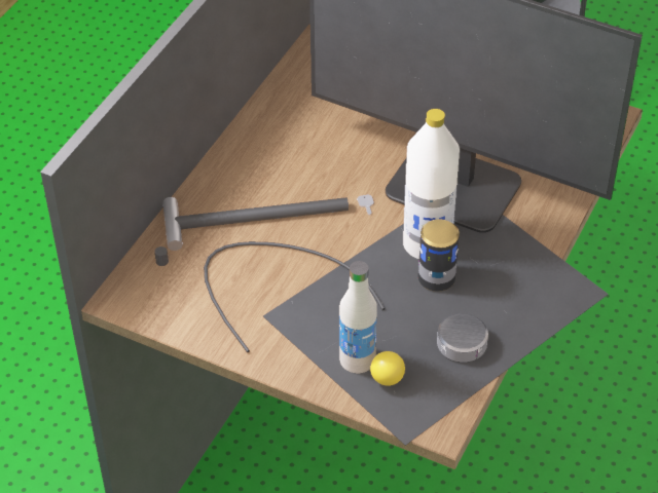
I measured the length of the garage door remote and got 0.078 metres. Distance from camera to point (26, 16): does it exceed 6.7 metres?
no
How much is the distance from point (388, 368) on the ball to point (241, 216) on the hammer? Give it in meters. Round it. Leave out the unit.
0.5
